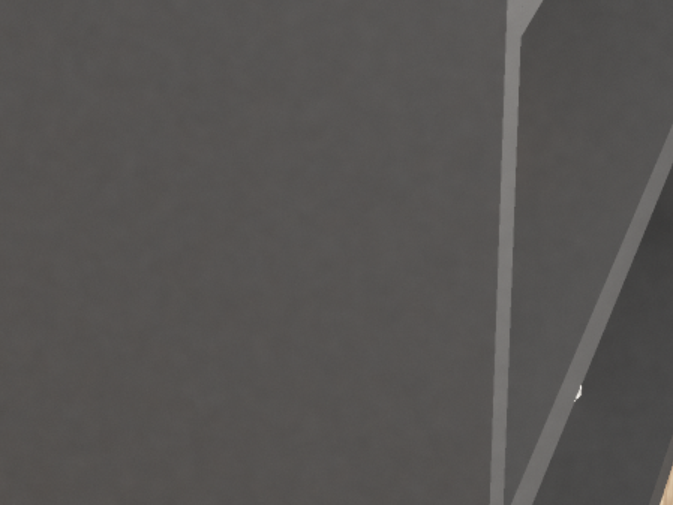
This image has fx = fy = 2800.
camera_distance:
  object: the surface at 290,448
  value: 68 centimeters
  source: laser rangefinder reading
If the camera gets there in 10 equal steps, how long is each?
6.8 centimeters
